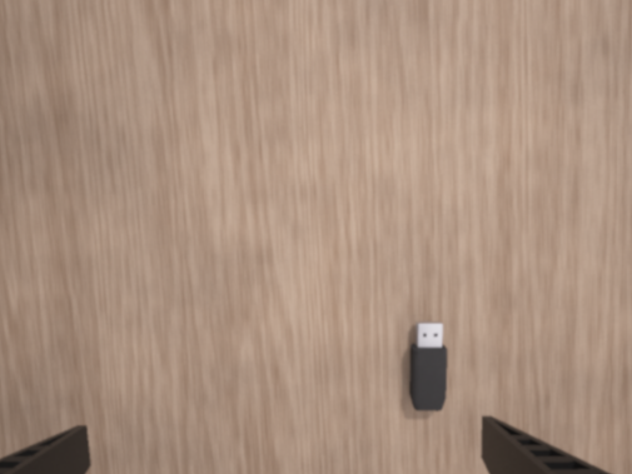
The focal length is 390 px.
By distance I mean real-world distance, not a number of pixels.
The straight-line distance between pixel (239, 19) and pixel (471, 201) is 14.2 centimeters.
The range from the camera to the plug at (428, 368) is 18.8 centimeters.
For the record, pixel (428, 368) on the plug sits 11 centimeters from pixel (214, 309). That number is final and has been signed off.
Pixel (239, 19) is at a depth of 18.6 centimeters.
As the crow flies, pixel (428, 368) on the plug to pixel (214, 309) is 11 centimeters.
